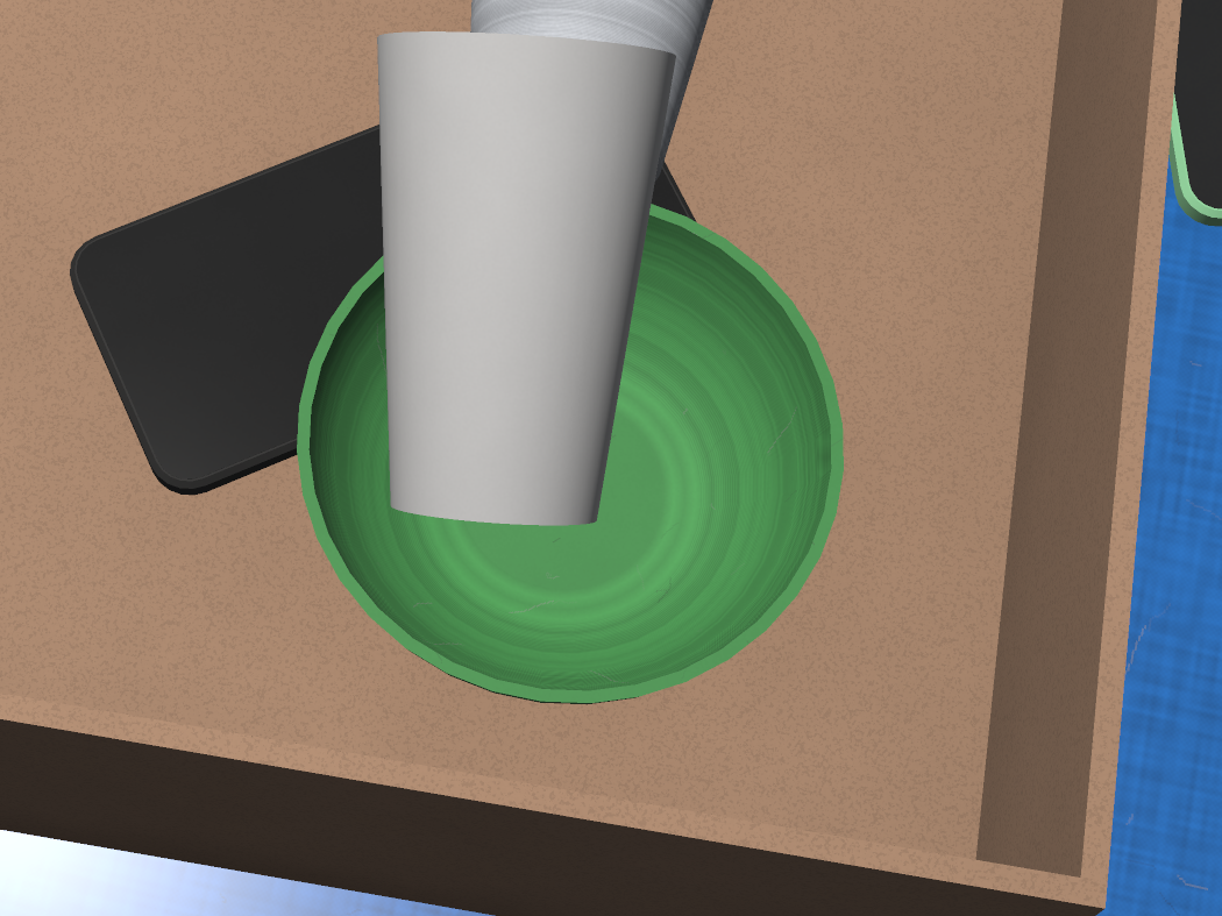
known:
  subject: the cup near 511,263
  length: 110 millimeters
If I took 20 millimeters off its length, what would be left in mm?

90 millimeters

